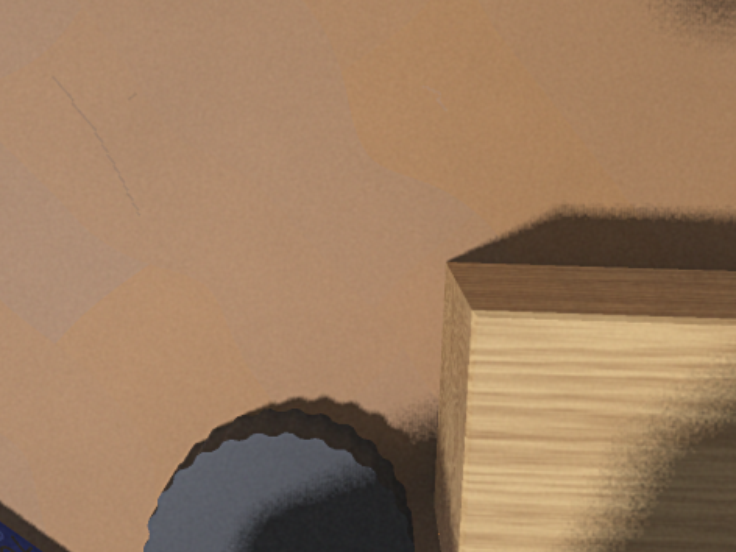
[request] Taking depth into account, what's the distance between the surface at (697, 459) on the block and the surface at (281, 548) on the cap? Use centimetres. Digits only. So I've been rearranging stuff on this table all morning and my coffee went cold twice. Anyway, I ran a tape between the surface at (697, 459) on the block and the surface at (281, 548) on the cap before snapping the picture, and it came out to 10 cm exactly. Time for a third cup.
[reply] 10
